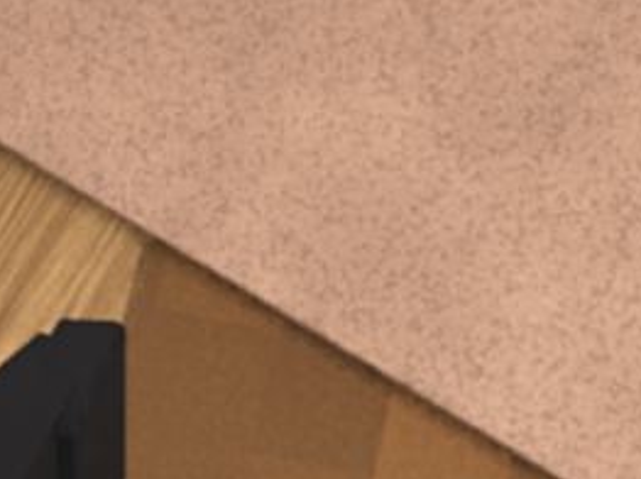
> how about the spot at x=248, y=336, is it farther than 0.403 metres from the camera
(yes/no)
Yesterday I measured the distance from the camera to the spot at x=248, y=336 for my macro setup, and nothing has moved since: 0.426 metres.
yes
